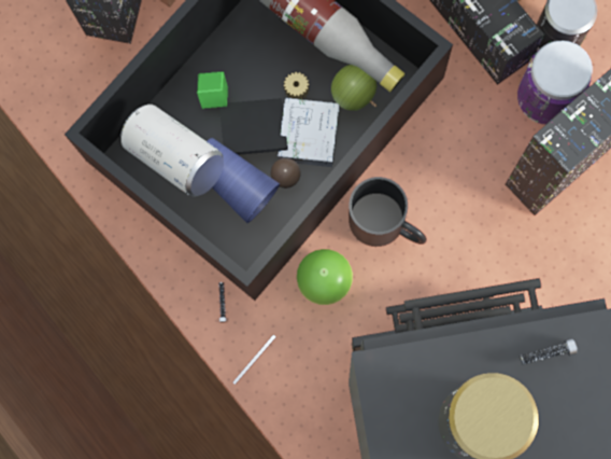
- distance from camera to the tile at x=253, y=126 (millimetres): 1441
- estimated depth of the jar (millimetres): 1363
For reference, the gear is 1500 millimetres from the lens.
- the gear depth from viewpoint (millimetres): 1500
